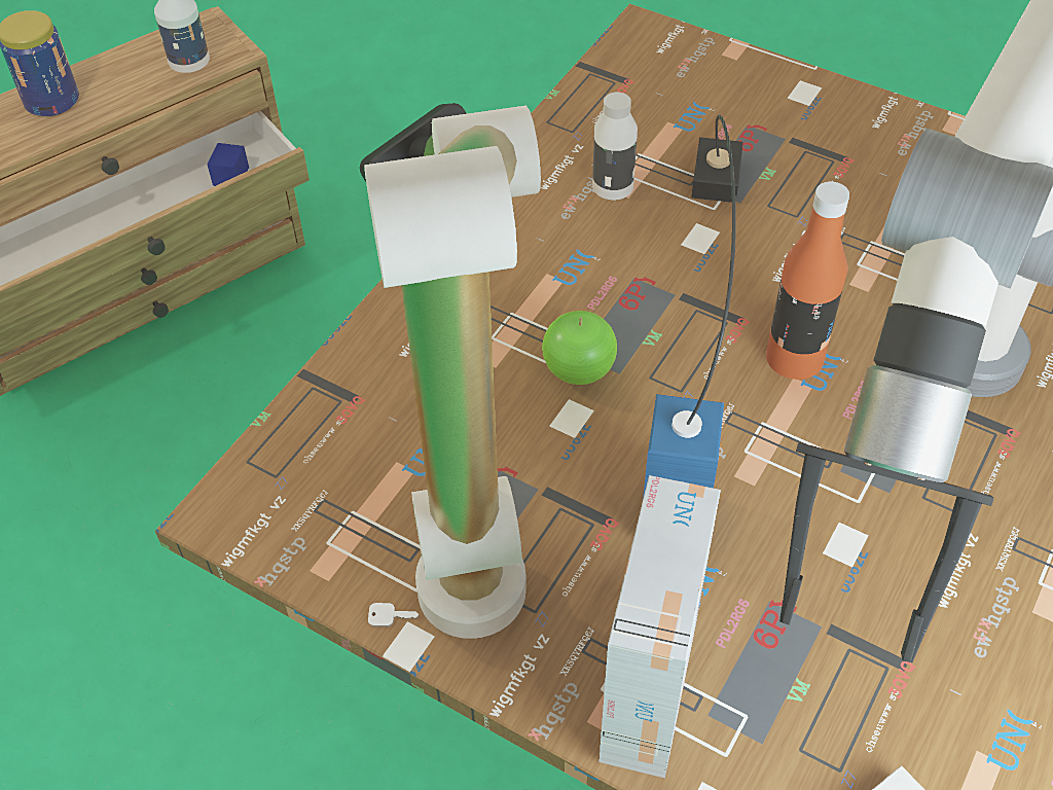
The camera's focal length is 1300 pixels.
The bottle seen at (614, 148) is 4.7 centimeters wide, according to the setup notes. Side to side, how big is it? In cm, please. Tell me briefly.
It's 4.7 centimeters, as stated.

